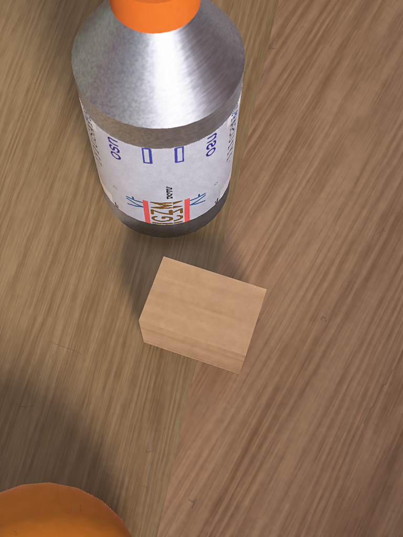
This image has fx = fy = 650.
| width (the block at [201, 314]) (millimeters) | 45 |
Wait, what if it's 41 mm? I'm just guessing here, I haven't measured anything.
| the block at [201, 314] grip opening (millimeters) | 45 |
